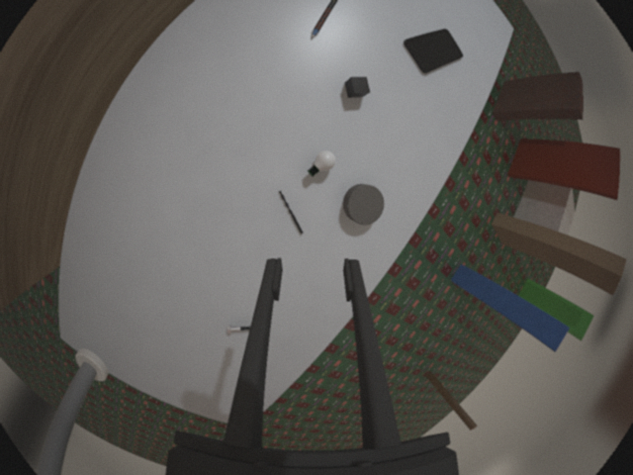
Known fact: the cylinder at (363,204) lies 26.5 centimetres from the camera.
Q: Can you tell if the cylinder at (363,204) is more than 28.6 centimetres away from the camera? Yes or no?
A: No.
